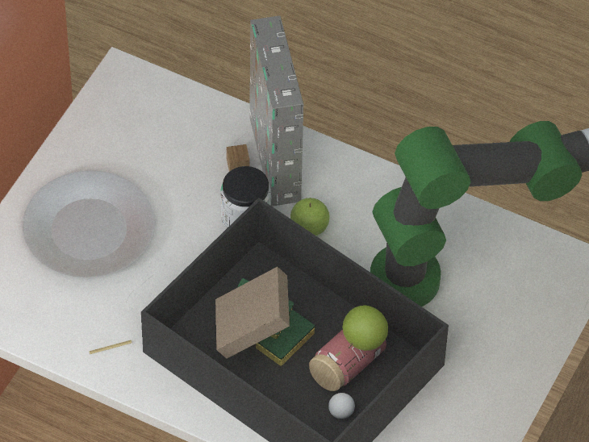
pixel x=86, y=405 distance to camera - 5.61 m.
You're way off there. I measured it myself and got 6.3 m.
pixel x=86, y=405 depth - 6.3 m.
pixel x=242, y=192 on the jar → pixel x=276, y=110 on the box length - 0.21 m.
